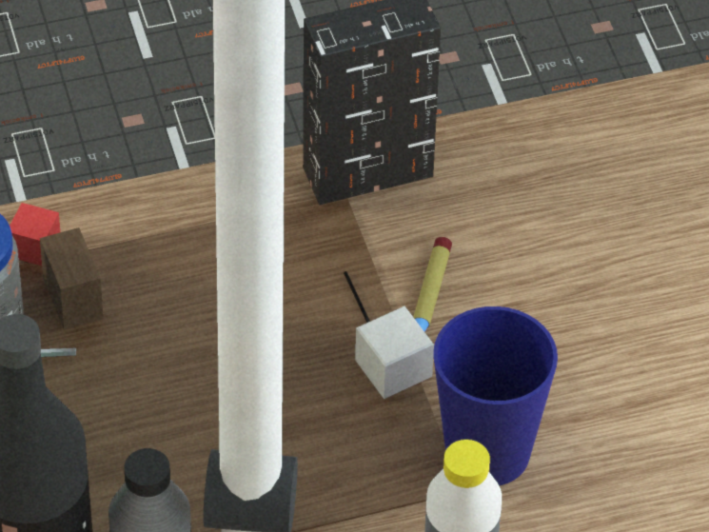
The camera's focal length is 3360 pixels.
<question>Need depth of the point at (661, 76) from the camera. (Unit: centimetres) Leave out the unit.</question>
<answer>263</answer>
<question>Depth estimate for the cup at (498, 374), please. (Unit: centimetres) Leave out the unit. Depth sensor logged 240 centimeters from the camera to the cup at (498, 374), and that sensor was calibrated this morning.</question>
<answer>240</answer>
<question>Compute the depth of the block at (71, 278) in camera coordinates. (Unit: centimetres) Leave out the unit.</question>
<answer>245</answer>
